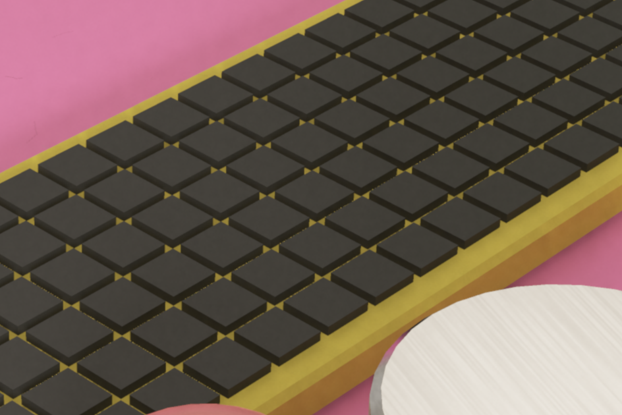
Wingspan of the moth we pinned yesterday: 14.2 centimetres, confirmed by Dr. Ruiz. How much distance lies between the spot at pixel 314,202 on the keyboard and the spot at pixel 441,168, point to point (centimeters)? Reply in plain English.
My estimate is 4.2 centimetres.
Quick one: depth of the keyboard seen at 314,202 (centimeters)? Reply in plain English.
Depth: 68.8 centimetres.
